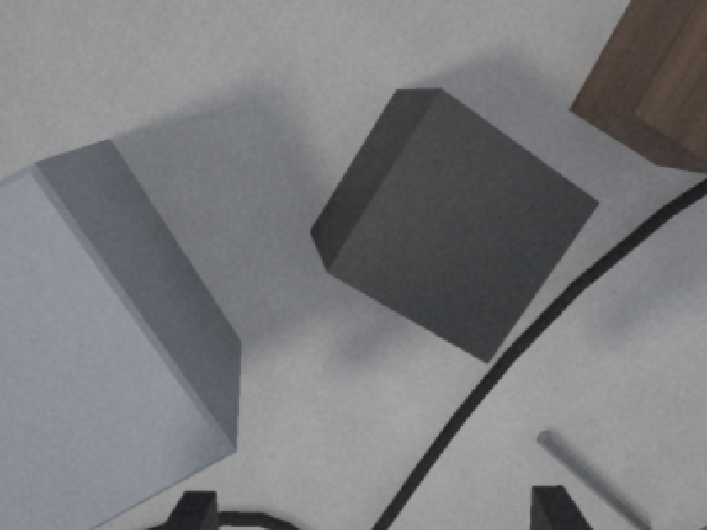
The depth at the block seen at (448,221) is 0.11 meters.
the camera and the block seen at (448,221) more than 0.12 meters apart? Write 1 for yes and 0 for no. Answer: 0
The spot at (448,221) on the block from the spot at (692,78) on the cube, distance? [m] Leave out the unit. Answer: 0.05
